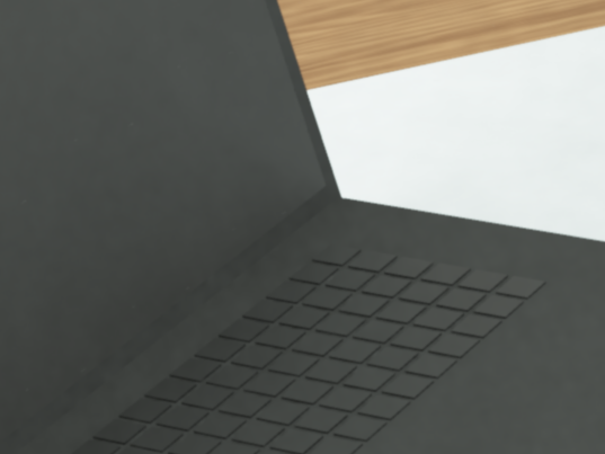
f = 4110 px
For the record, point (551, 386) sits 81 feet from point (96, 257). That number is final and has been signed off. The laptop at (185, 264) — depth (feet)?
Approx. 5.9 feet.
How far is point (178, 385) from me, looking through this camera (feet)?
Approx. 5.7 feet.
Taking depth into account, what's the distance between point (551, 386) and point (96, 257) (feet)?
About 0.7 feet, going by the photo. Is 81 feet a typo?
